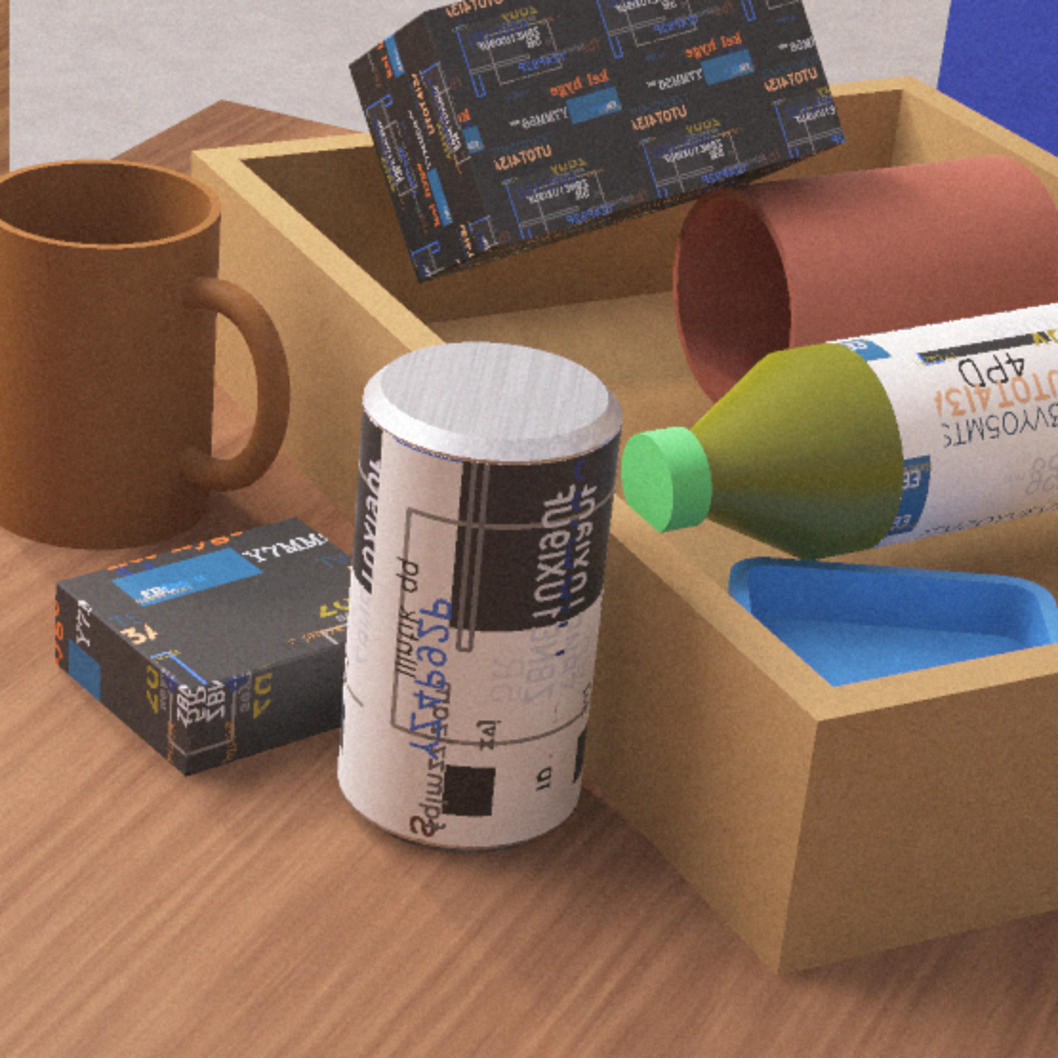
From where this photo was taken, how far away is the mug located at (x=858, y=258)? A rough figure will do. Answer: Approx. 0.96m.
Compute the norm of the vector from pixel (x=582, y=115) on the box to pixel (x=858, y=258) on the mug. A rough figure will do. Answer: Approx. 0.11m.
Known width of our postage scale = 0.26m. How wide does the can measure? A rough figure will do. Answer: Approx. 0.06m.
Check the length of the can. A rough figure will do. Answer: Approx. 0.13m.
